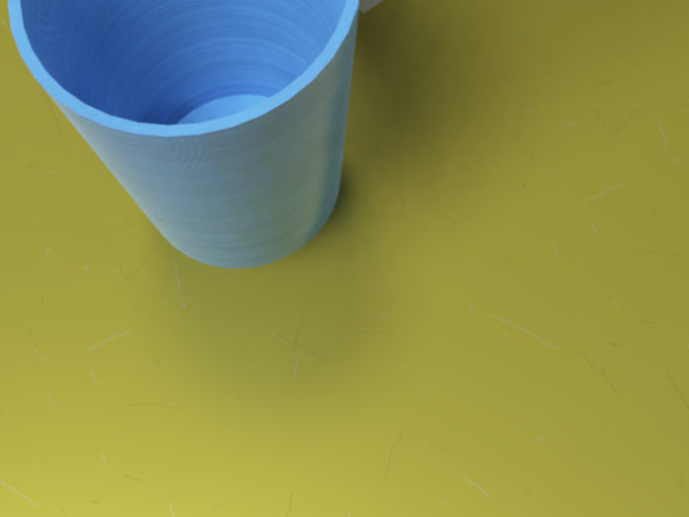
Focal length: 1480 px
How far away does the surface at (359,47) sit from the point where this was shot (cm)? About 47.8 cm
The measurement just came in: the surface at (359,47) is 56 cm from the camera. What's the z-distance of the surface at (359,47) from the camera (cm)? 56 cm
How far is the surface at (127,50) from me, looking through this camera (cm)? About 50 cm
